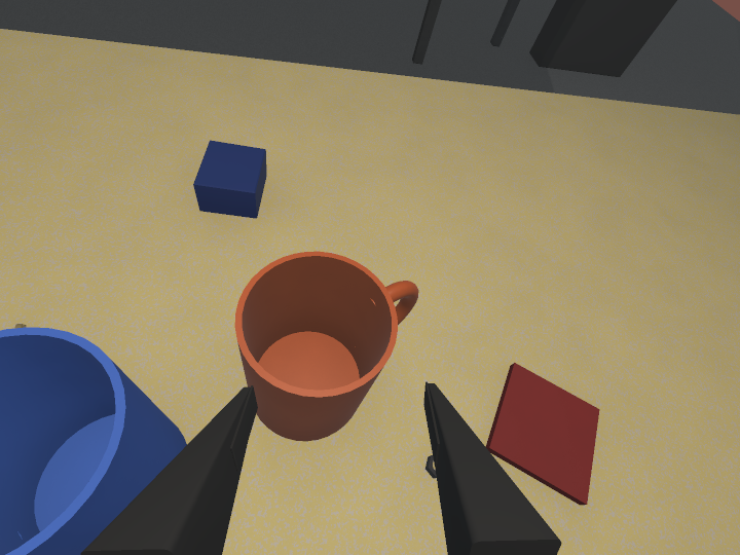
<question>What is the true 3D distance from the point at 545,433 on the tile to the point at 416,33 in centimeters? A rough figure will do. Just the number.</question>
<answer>263</answer>
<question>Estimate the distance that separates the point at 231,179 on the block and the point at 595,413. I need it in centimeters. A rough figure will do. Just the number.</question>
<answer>33</answer>
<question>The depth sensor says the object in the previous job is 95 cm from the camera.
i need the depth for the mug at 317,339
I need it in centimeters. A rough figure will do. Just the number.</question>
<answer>28</answer>
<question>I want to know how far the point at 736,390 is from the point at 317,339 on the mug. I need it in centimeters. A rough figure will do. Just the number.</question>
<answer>36</answer>
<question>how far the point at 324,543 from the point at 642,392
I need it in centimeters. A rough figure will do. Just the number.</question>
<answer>27</answer>
